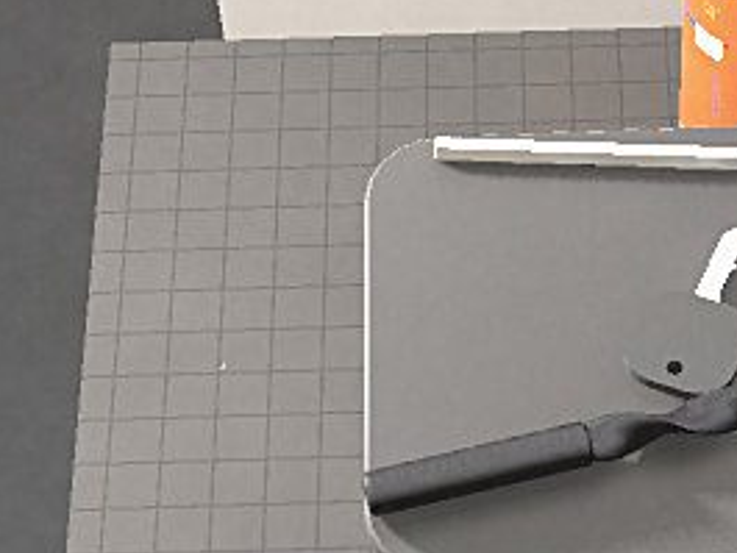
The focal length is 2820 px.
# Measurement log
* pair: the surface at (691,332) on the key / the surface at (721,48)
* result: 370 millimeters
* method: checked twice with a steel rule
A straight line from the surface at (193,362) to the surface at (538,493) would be 422 millimeters long.
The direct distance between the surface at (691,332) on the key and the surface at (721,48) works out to 370 millimeters.
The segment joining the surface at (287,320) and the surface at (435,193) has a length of 369 millimeters.
